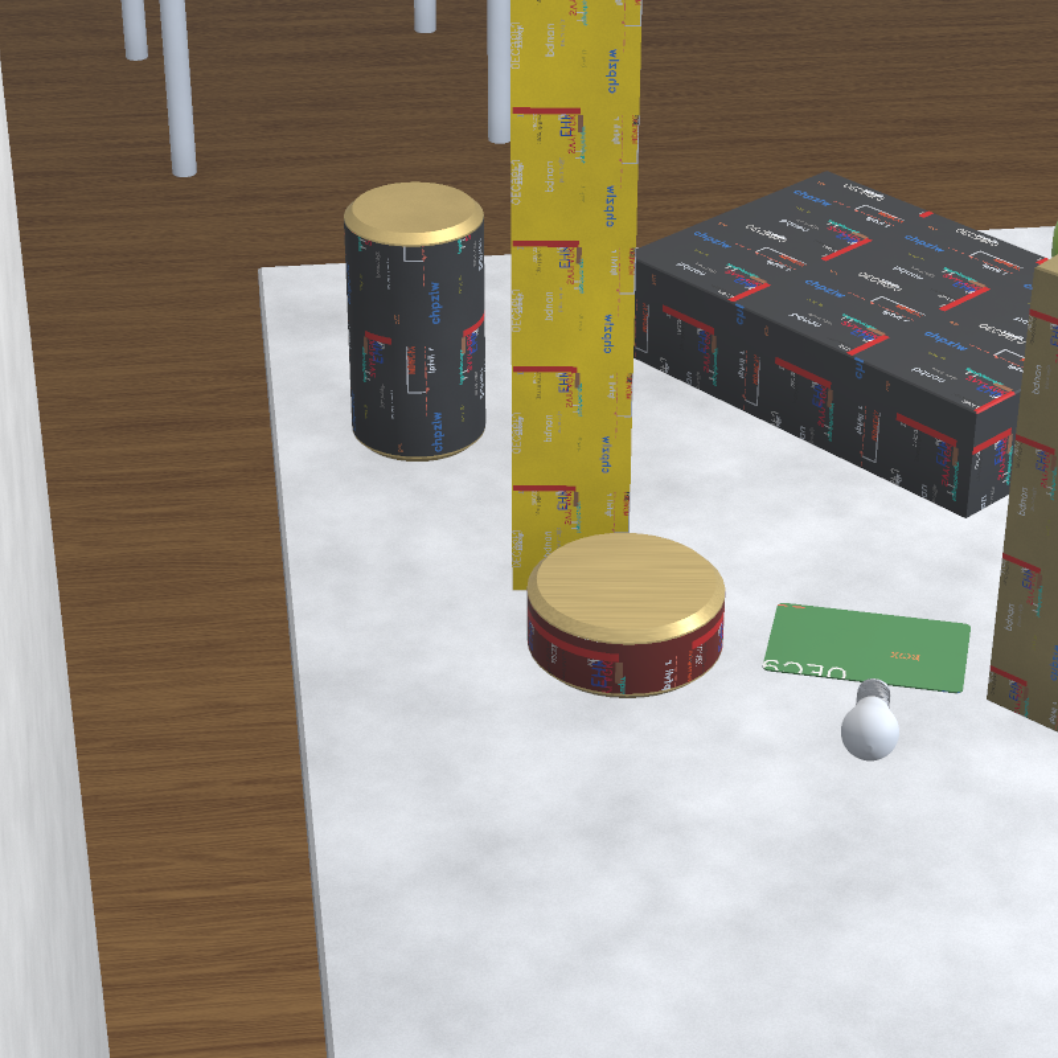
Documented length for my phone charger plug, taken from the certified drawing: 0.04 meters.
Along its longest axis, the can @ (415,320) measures 0.133 meters.
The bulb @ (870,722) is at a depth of 1.061 meters.
